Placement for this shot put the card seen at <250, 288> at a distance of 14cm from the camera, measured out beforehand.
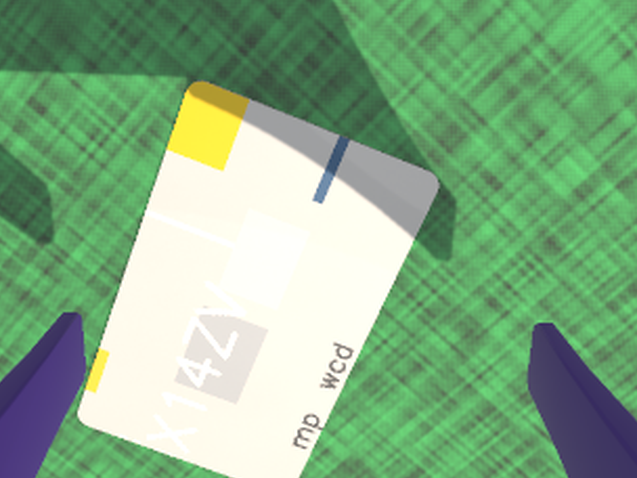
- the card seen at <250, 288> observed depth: 14cm
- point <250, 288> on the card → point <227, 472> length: 4cm
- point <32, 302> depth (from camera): 14cm
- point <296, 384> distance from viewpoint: 15cm
